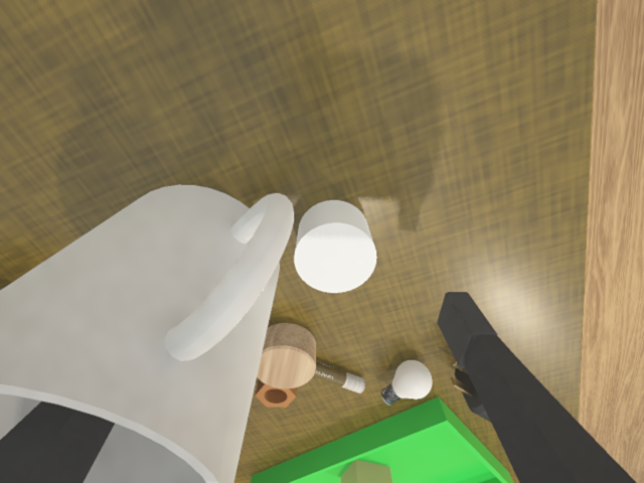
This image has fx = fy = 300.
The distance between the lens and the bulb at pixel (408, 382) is 19.8 centimetres.
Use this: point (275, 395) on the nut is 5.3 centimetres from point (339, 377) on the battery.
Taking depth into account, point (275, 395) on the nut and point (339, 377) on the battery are 5.3 centimetres apart.
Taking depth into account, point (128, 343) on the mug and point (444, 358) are 20.9 centimetres apart.
